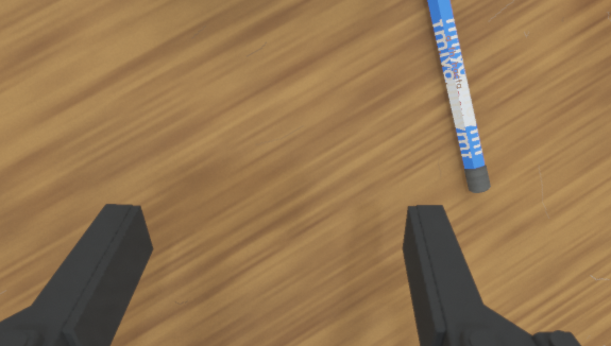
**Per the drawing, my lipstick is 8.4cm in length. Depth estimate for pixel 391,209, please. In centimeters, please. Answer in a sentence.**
Seen from the camera, pixel 391,209 lies at a depth of 18.9cm.

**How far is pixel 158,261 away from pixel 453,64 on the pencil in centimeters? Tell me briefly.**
Straight-line distance, pixel 453,64 on the pencil to pixel 158,261: 13.9cm.

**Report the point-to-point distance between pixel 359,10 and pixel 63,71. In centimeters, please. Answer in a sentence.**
Between pixel 359,10 and pixel 63,71, the distance is 11.2cm.

